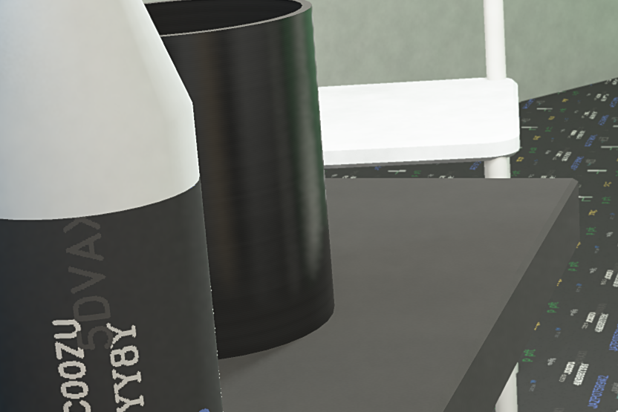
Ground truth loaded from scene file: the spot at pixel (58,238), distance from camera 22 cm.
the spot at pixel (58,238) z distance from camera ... 22 cm
